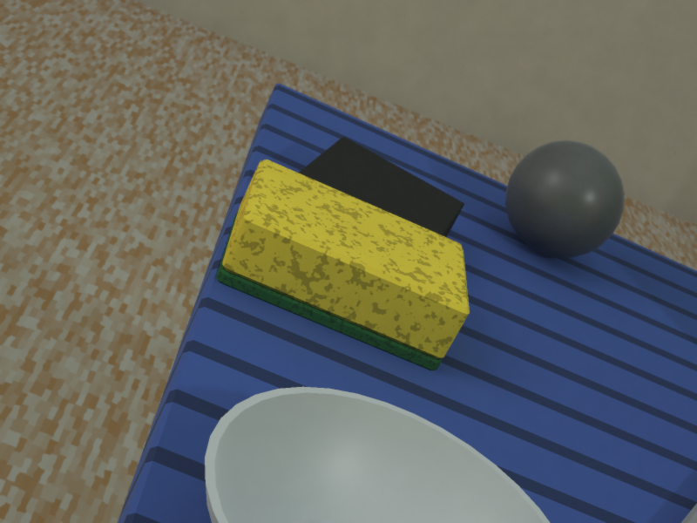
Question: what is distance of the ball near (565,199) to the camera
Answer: 65.8 centimetres

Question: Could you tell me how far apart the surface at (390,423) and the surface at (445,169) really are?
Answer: 36 centimetres

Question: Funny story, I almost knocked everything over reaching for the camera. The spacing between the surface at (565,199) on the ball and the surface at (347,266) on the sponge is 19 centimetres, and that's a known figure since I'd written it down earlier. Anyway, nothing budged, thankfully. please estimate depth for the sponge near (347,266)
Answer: 48 centimetres

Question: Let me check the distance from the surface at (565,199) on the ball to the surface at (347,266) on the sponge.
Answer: 19 centimetres

